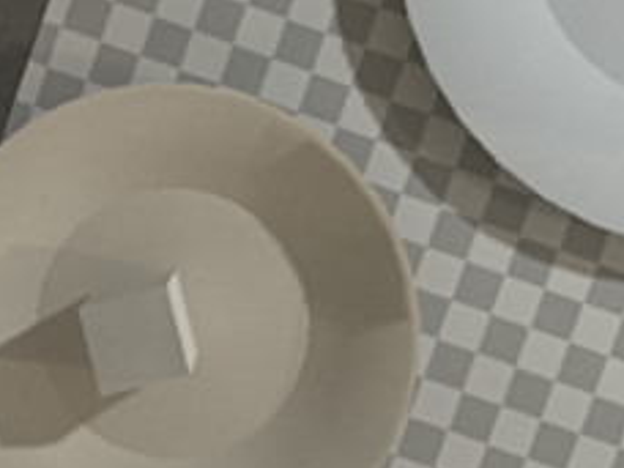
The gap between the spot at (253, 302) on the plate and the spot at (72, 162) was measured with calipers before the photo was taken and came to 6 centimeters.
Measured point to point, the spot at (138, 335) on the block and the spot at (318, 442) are 6 centimeters apart.
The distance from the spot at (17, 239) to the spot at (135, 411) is 6 centimeters.
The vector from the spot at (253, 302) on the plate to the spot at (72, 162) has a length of 6 centimeters.
